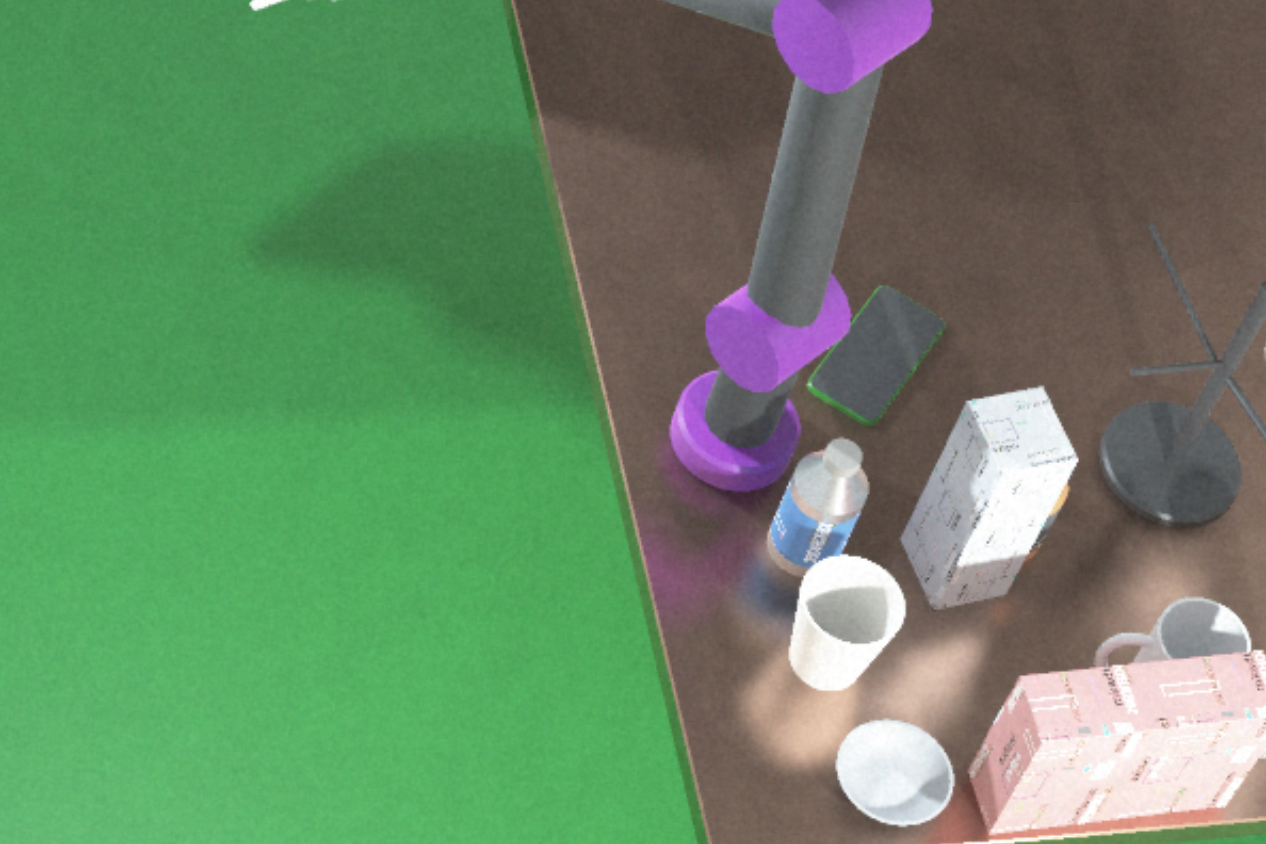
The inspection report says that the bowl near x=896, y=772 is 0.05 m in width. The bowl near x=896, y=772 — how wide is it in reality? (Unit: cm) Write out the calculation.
Physical size = 5.0 cm (from the question)
No estimate is needed, so the answer is 5.0 cm.
